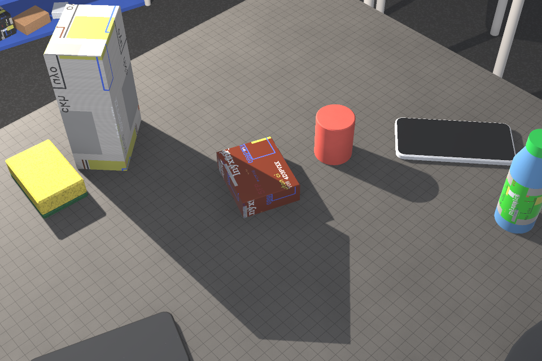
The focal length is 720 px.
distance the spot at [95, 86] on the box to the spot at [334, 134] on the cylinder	0.274 m.
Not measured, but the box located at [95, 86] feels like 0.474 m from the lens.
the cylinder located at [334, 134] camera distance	0.839 m.
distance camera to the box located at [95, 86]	0.776 m.
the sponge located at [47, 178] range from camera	0.827 m.
